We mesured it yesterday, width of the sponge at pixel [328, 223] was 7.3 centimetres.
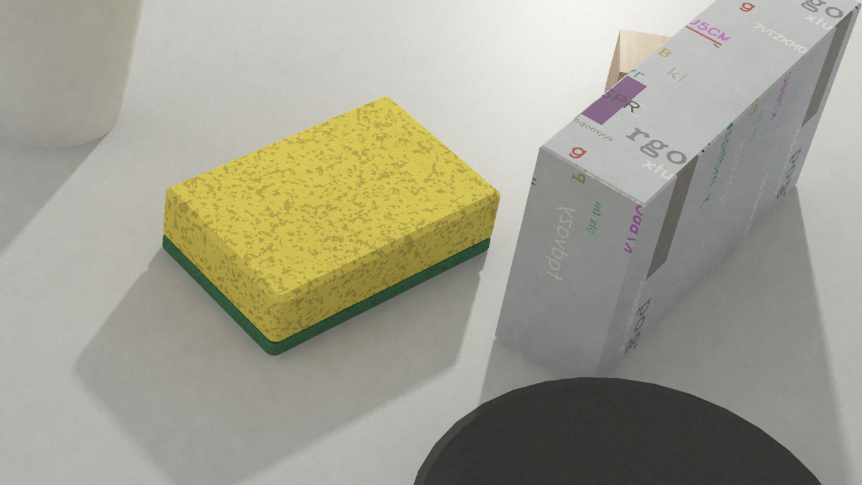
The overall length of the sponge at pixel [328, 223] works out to 10.8 centimetres.
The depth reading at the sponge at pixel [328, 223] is 67.7 centimetres.
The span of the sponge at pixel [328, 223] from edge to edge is 7.3 centimetres.
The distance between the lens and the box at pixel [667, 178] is 62.4 centimetres.
